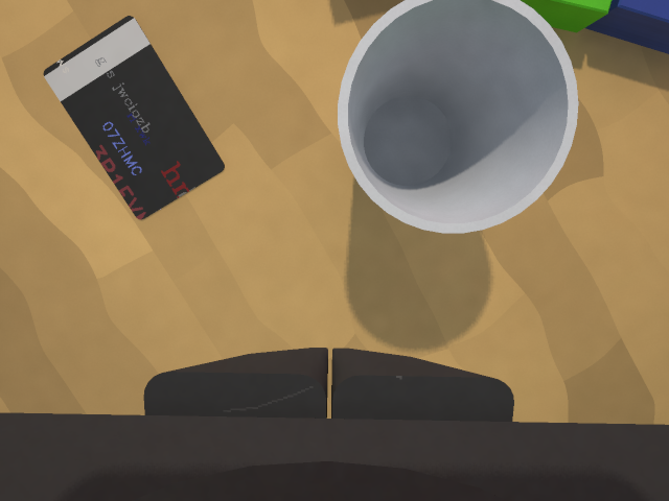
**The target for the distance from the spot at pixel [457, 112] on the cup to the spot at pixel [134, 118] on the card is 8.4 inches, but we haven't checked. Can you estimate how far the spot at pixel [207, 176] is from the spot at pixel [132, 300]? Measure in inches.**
3.1 inches

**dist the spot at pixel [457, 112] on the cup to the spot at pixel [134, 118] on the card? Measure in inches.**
6.2 inches

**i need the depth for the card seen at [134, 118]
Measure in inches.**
8.9 inches

